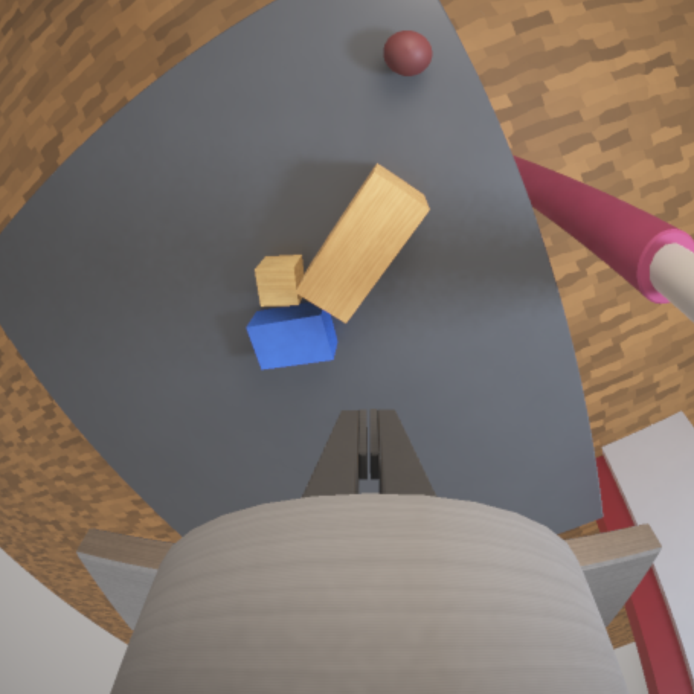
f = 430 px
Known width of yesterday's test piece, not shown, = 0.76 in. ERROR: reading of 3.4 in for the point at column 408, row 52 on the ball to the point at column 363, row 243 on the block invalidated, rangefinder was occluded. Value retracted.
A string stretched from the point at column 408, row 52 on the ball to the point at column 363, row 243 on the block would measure 6.7 in.
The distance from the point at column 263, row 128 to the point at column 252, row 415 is 14 in.
